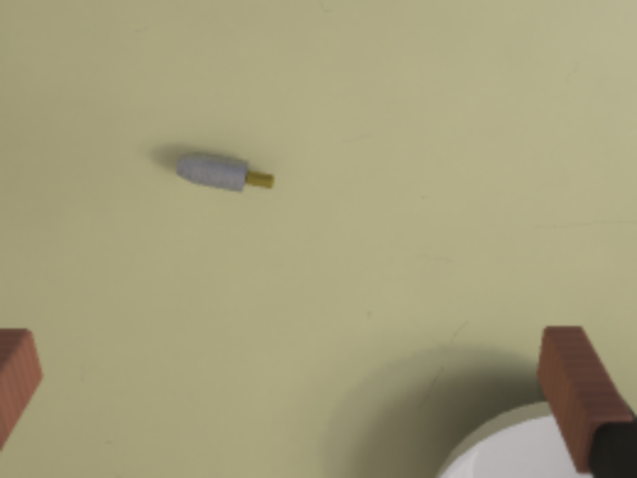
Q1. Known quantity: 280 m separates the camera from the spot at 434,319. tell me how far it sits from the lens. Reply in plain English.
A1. Roughly 275 millimetres. The 280 m figure must have the wrong number or unit.

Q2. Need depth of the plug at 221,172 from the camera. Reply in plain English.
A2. Somewhere near 232 millimetres.

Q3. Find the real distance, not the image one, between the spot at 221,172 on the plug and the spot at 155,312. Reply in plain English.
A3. Around 78 millimetres.

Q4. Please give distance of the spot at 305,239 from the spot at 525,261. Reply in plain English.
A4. approx 91 millimetres

